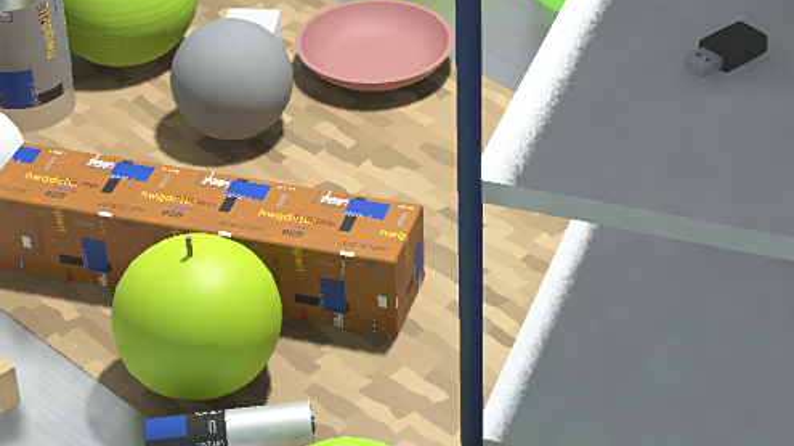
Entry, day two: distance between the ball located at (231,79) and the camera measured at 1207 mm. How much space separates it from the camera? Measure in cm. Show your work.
Depth ≈ 120.7 cm (as stated)
So the depth is 120.7 cm.
